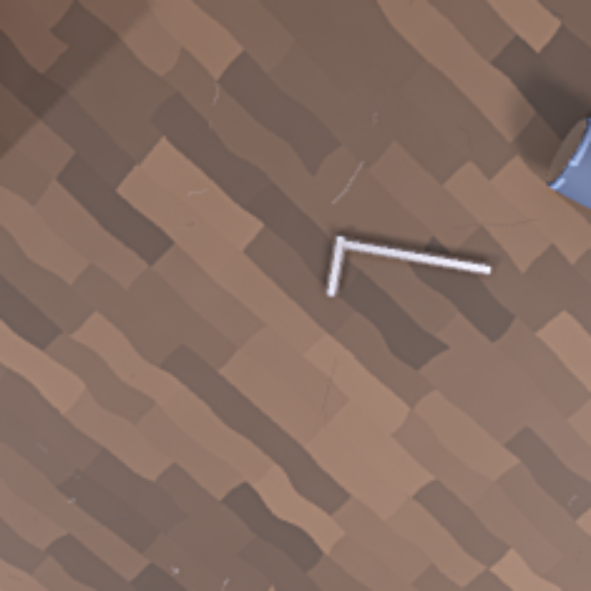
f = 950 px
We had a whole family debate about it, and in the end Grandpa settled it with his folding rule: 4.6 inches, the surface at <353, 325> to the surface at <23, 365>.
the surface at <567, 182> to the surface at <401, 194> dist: 2.1 inches.
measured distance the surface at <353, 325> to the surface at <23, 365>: 4.6 inches.
